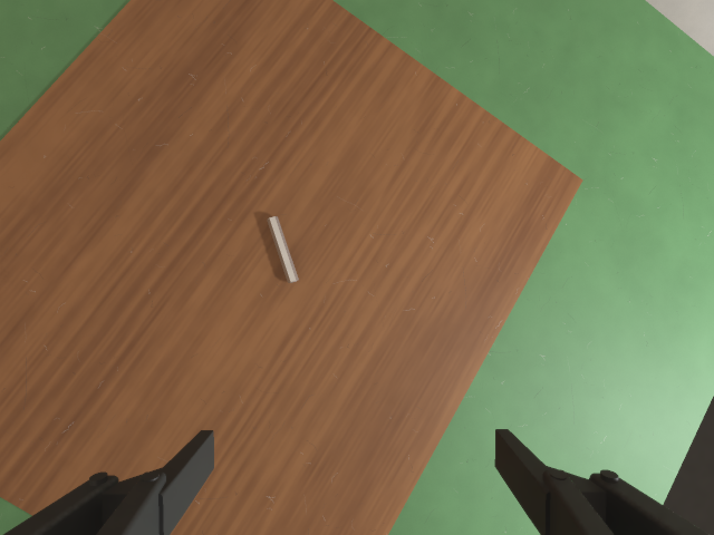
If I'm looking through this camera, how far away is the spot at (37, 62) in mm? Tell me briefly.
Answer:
Approximately 266 mm.
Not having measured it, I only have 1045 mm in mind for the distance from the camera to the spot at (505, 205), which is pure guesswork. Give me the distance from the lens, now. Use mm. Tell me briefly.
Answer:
Approximately 306 mm.
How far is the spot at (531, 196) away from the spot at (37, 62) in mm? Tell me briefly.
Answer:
Around 372 mm.
